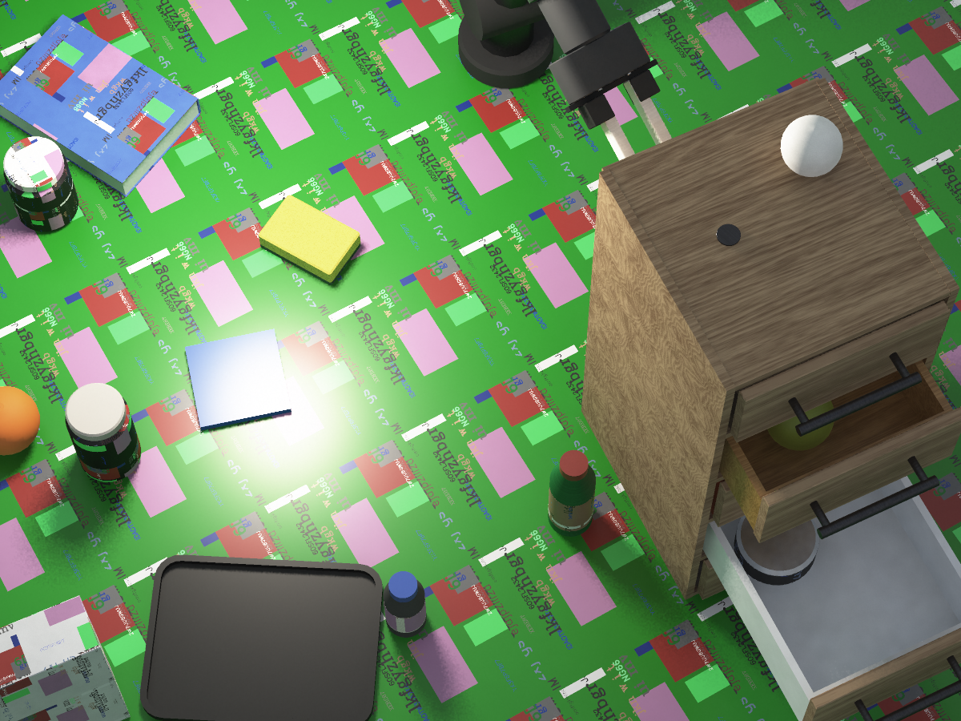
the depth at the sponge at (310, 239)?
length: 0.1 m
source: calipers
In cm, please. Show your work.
Physical size = 10.0 cm (as stated)
Edges: (270, 218), (348, 261)
Size in pixels = sqrt((348 - 270)^2 + (261 - 218)^2) = 89 px
Focal length ≈ 2410 px
Distance from the camera = focal length * physical size / size in pixels = 2410 * 10.0 / 89 = 270.8 cm
